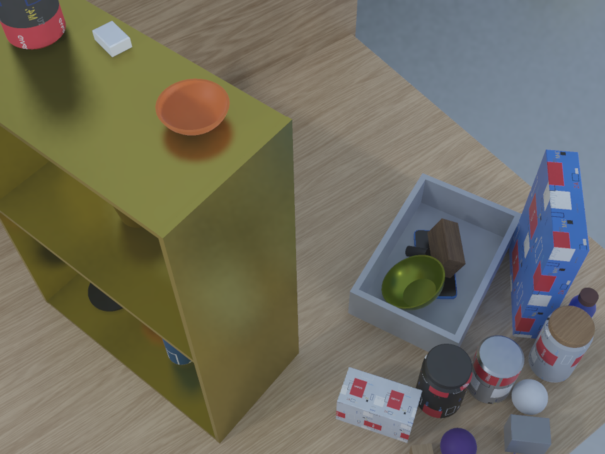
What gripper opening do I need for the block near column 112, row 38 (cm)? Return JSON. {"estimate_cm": 4.3}
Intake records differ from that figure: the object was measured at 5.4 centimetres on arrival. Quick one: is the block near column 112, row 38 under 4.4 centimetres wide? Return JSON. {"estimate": false}
